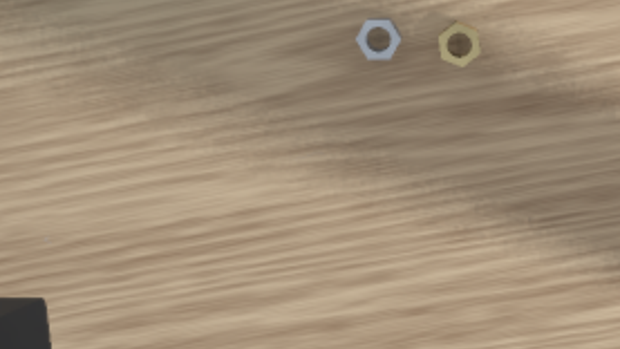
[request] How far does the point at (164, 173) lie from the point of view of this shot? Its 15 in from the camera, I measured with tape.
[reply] 15 in
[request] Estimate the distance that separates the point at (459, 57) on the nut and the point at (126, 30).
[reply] about 5 in
